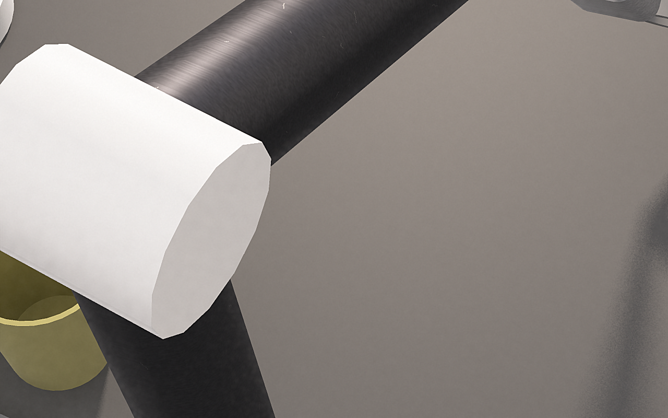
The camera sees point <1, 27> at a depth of 1353 millimetres.
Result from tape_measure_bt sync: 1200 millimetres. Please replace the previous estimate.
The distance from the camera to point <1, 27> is 1200 millimetres.
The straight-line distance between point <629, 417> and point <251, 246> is 215 millimetres.
